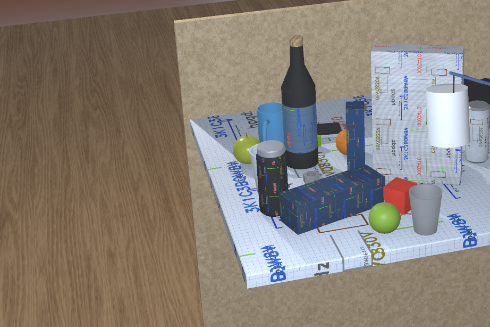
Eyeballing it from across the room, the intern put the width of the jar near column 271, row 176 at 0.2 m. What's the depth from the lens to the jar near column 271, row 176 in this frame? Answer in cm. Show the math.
True size ≈ 5.9 cm
Edge pixels: (258, 179), (287, 177)
Size in pixels = √((287 − 258)² + (179 − 177)²) = 29 px
Focal length ≈ 990 px
Distance from the camera = focal length × true size / size in pixels = 990 × 5.9 / 29 = 201.4 cm
